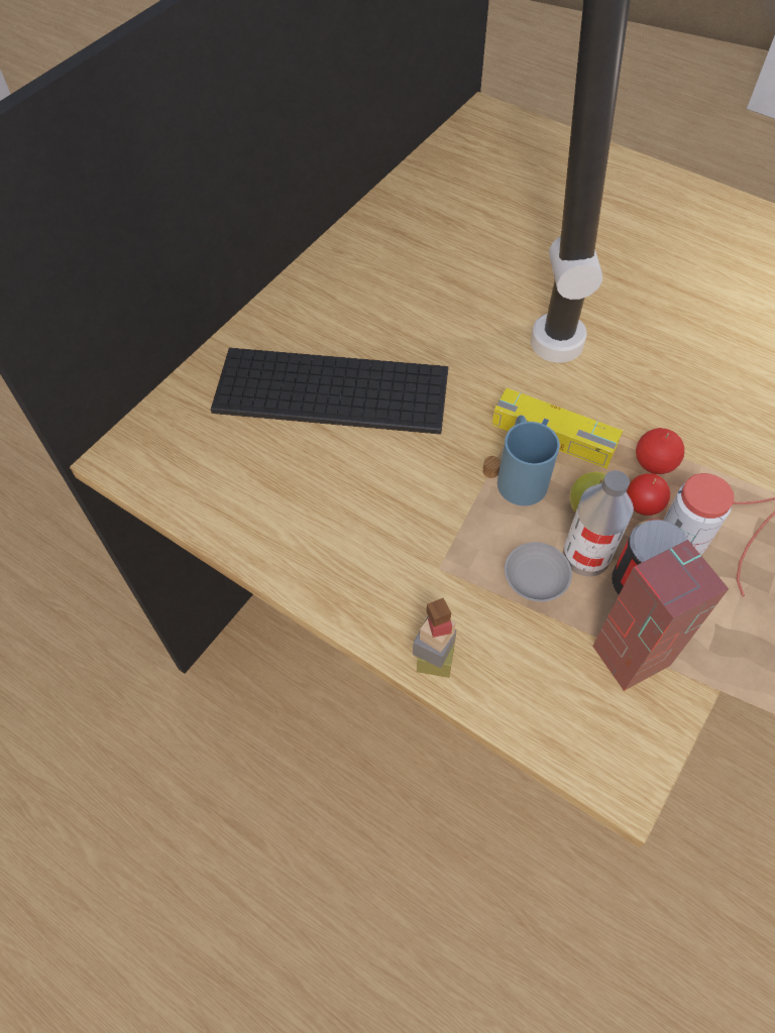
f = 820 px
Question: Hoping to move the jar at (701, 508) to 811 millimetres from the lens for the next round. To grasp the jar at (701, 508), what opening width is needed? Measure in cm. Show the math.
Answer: Depth ≈ 105.9 cm
Endpoints: (677, 494), (722, 523)
Size in pixels = √((722 - 677)² + (523 - 494)²) = 54 px
Physical size = depth × size in pixels / focal length = 105.9 × 54 / 820 = 7.0 cm
